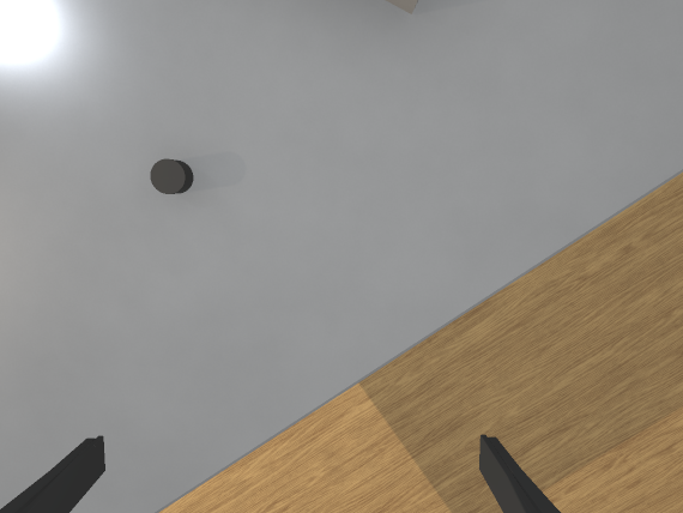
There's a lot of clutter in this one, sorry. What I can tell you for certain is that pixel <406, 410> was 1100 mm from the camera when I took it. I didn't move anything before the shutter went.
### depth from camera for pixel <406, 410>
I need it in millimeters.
1100 mm

